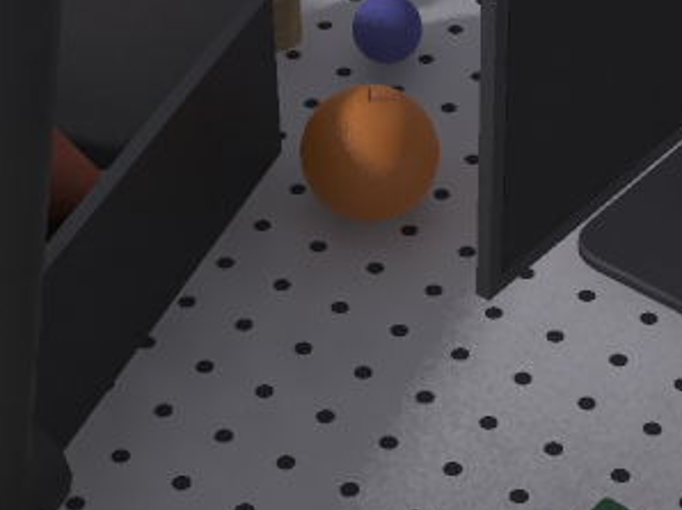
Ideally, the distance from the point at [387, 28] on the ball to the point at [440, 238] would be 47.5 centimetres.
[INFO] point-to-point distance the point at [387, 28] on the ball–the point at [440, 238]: 17.7 centimetres.
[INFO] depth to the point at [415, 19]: 135.5 centimetres.
